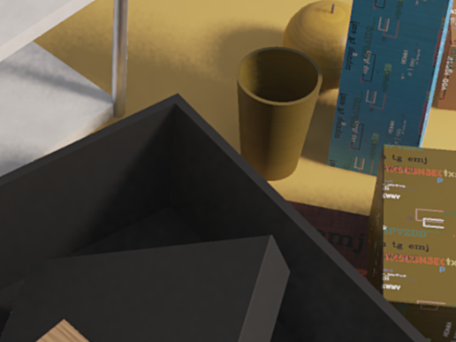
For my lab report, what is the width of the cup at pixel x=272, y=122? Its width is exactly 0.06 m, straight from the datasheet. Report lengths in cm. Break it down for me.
Actual size ≈ 6.0 cm (as stated)
Answer: 6.0 cm
